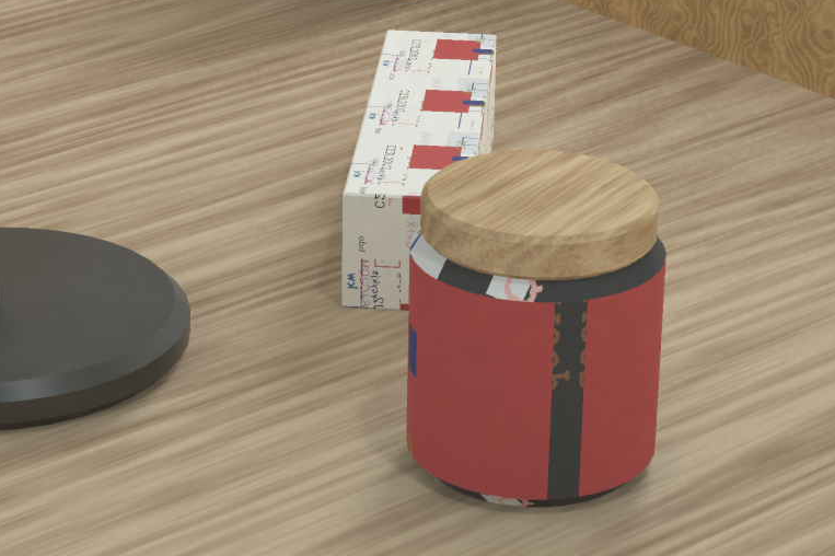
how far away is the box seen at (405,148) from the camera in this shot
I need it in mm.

1116

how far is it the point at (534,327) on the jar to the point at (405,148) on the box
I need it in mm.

206

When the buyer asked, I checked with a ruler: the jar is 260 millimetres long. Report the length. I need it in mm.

260

